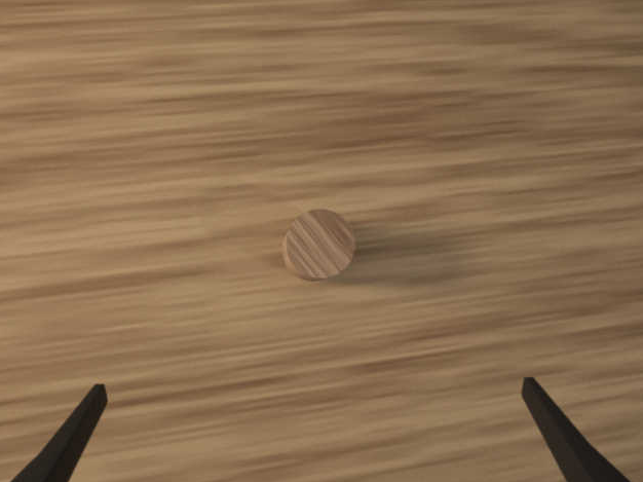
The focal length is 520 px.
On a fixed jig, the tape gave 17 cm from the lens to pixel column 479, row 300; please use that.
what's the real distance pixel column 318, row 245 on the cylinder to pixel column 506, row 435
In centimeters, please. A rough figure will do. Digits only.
9
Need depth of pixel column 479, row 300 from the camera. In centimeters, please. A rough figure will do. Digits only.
17
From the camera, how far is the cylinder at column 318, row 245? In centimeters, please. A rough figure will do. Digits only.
15
